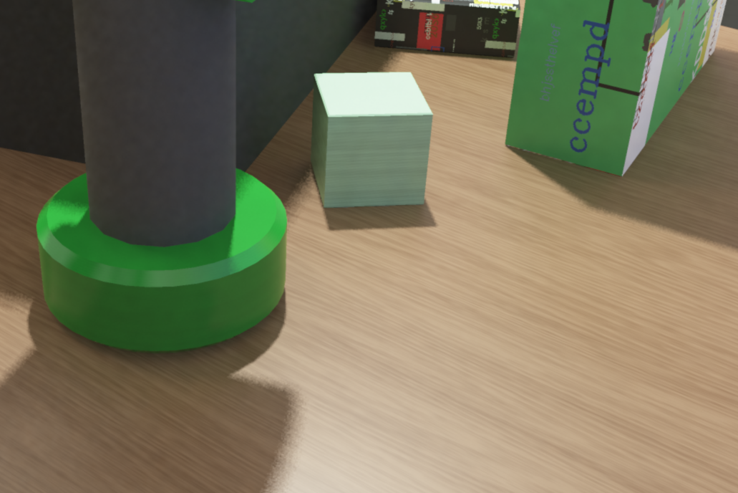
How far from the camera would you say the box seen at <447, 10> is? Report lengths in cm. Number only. 63
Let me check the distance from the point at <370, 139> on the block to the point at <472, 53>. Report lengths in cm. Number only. 20.1
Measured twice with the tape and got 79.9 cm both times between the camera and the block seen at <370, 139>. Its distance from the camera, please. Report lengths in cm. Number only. 79.9
